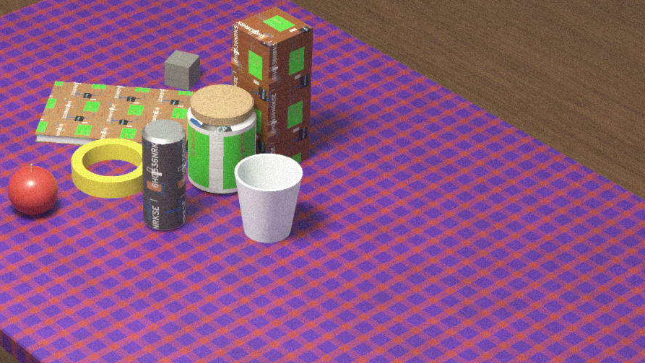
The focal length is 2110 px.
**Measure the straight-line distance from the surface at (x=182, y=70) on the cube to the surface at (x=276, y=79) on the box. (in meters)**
0.27 metres.

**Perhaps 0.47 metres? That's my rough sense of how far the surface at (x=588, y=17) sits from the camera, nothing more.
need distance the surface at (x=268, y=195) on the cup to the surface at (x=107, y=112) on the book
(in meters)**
0.36 metres.

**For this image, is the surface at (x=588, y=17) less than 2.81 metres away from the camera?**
Nope.

